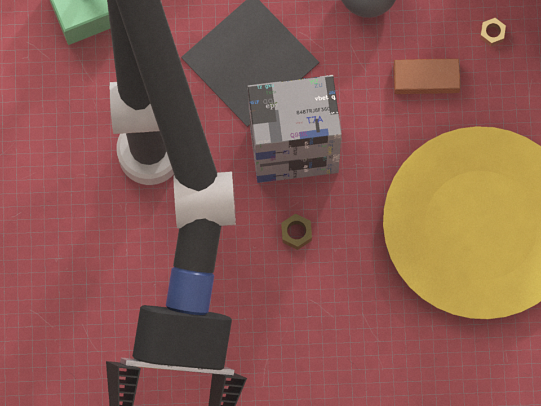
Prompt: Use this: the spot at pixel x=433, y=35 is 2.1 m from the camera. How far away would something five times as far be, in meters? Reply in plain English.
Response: That comes to 10.5 m.

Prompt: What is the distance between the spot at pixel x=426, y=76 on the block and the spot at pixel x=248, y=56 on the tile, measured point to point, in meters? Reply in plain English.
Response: Straight line: 0.15 m.

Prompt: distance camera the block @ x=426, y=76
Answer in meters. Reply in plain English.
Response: It's 2.08 m away.

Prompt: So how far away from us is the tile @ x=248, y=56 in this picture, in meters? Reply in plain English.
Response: The depth is 2.09 m.

